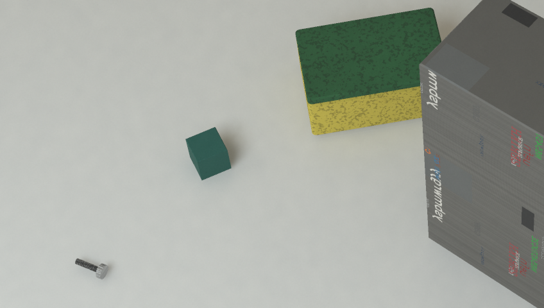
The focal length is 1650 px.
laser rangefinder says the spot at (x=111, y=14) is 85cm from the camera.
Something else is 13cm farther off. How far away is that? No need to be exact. That comes to 98cm.
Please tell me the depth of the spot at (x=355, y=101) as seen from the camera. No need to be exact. The spot at (x=355, y=101) sits 77cm from the camera.
